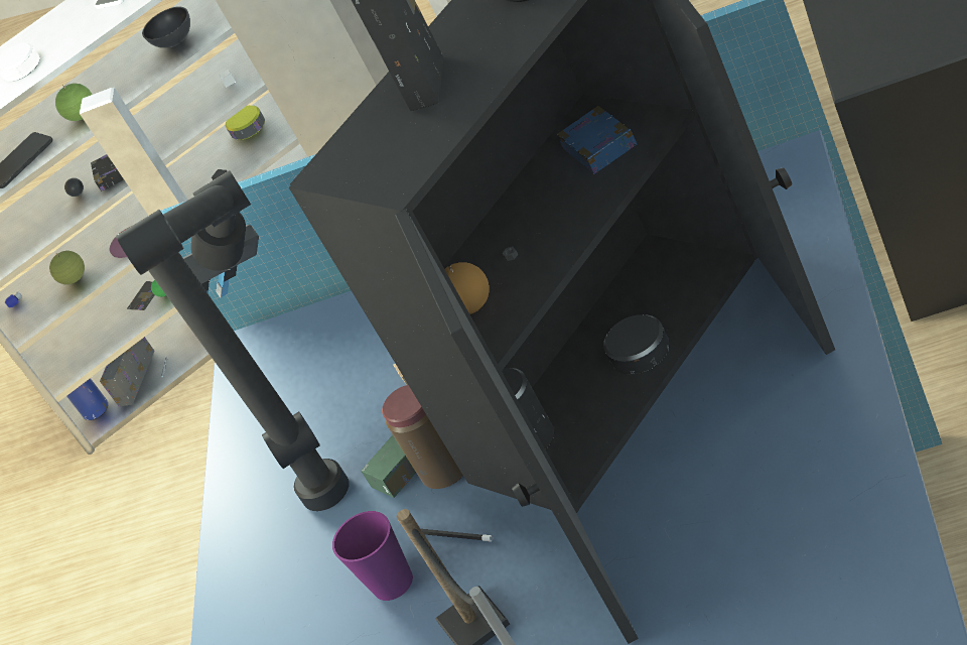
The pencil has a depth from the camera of 2.58 m.
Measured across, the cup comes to 0.07 m.
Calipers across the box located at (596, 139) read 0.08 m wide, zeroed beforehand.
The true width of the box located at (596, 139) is 0.08 m.
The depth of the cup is 2.59 m.
